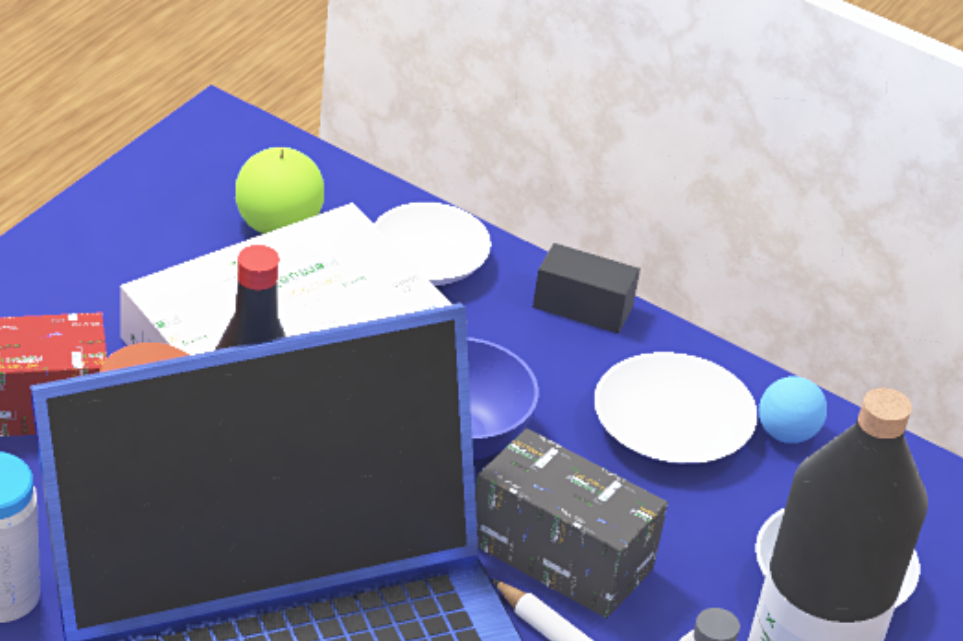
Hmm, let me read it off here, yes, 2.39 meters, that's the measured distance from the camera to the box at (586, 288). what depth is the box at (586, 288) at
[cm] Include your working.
Depth ≈ 239.0 cm, as given
There's nothing to calculate: the depth is 239.0 cm.
